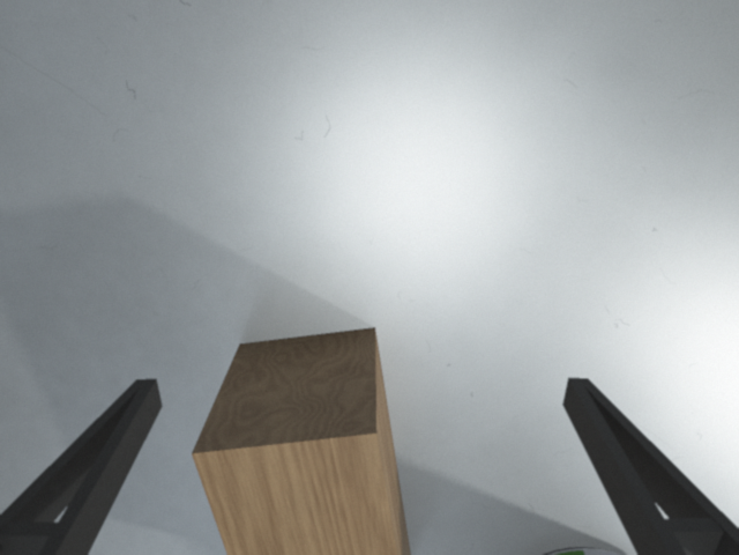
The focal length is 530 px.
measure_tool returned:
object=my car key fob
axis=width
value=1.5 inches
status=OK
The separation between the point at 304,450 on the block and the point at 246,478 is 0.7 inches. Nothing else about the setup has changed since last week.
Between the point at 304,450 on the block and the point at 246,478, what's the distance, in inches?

0.7 inches

